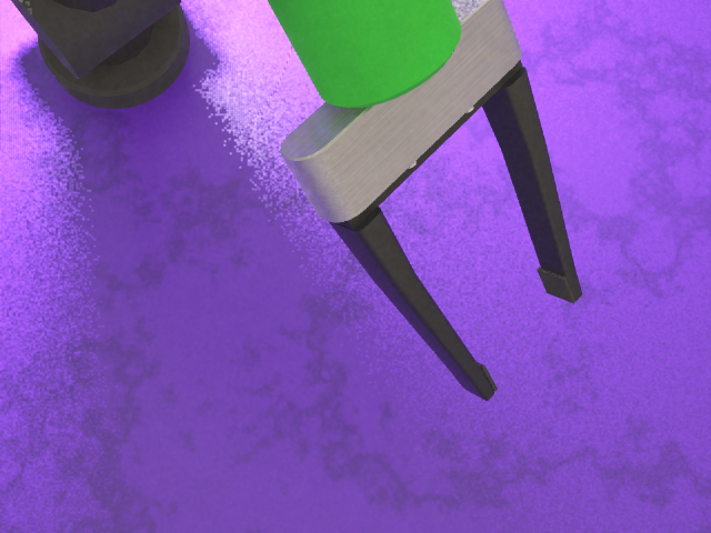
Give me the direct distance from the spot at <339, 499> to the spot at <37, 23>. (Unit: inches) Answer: 18.5
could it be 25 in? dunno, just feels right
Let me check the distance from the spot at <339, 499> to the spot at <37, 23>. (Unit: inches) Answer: 18.5
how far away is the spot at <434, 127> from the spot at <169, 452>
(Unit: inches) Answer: 20
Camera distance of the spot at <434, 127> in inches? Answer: 12.8
